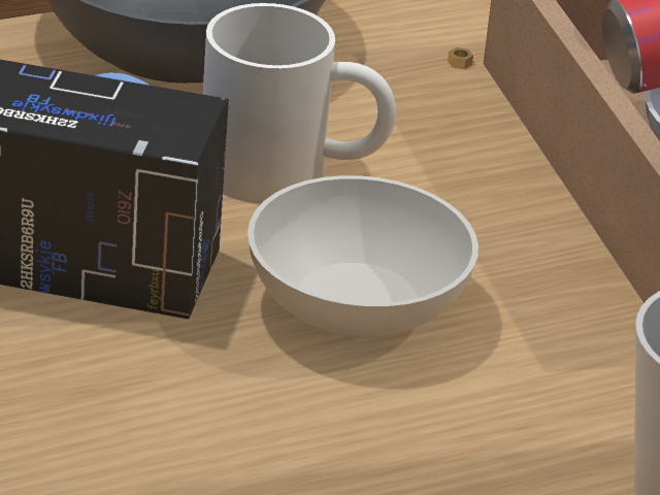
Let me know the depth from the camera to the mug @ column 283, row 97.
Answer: Approx. 144 cm
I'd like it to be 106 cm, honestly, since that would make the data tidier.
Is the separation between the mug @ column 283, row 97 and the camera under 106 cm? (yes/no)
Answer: No
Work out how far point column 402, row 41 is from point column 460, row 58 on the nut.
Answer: Approx. 4 cm
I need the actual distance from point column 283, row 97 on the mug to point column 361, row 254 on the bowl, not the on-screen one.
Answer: Approx. 9 cm
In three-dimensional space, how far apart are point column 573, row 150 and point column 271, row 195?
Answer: Approx. 17 cm
